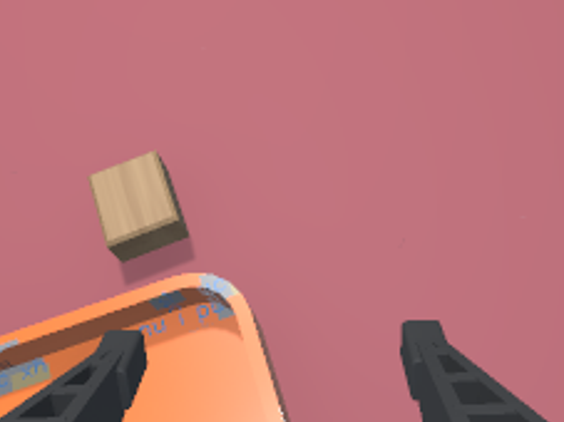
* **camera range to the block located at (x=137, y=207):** 8.9 in
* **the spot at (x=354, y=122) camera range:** 9.7 in
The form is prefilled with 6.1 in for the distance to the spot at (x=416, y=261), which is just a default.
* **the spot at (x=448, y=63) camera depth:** 9.9 in
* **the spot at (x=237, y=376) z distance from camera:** 8.2 in
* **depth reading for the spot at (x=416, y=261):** 8.6 in
